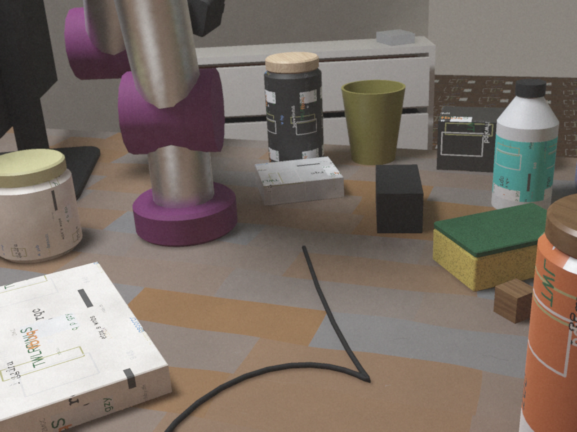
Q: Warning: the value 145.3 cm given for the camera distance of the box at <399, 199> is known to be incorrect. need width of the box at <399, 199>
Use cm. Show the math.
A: Depth ≈ 70.3 cm
Edge pixels: (376, 198), (423, 198)
Size in pixels = 423 - 376 = 47 px
Focal length ≈ 700 px
True size = depth · size in pixels / focal length = 70.3 · 47 / 700 = 4.7 cm
